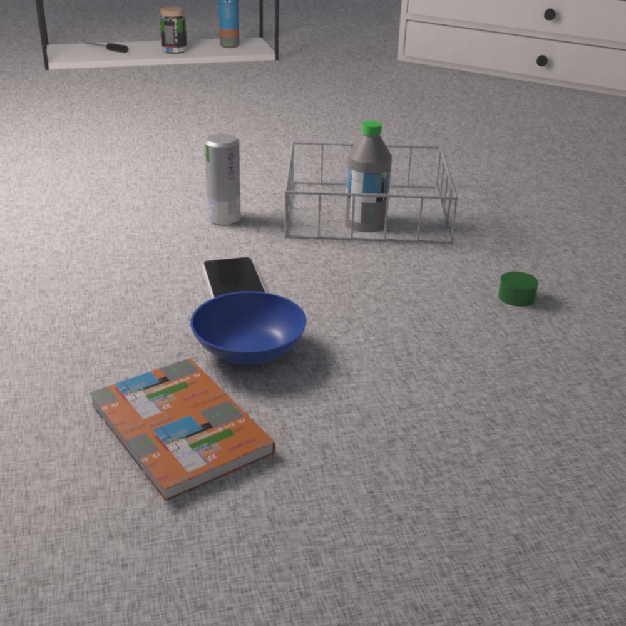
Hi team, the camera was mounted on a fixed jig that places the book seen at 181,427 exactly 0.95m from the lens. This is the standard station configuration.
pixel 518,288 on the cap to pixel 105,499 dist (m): 0.679
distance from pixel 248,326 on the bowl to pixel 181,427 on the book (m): 0.247
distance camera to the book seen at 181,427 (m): 0.95
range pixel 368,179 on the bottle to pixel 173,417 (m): 0.618
